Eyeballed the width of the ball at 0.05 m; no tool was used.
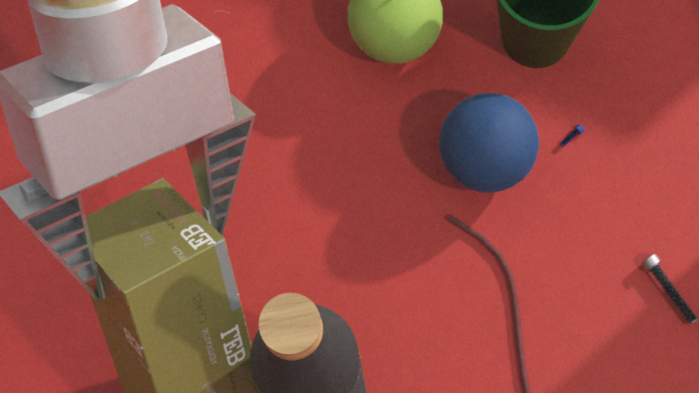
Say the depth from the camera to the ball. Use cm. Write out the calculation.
Physical size: about 6.4 cm
Opposite edges: (440, 143), (538, 143)
Size in the image = 538 - 440 = 98 px
Focal length: about 1290 px
Depth = focal length * physical size / size in the image = 1290 * 6.4 / 98 = 84.2 cm
